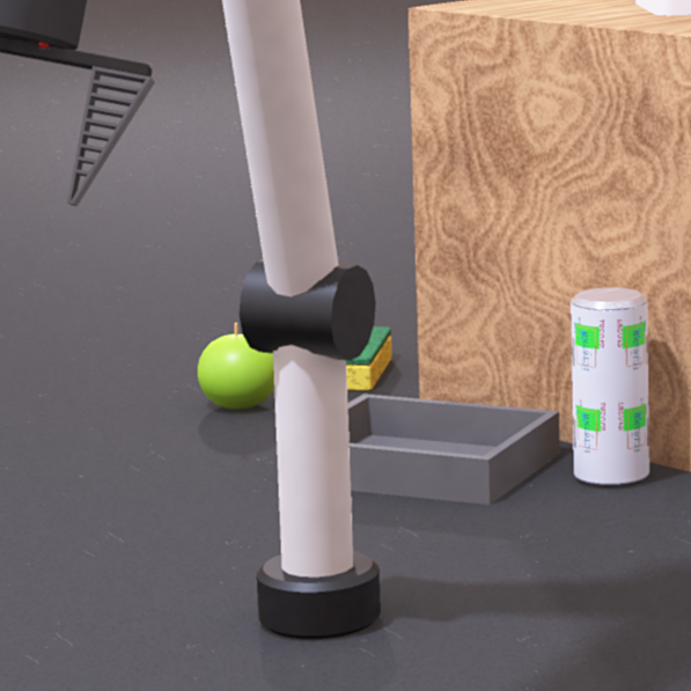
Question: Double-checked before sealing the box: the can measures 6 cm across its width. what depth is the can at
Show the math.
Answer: Real size = 6.0 cm (as stated)
Edges: (573, 388), (647, 387)
Size in pixels = sqrt((647 - 573)**2 + (388 - 387)**2) = 74 px
Focal length ~ 2660 px
Distance = focal length * real size / size in pixels = 2660 * 6.0 / 74 = 215.7 cm
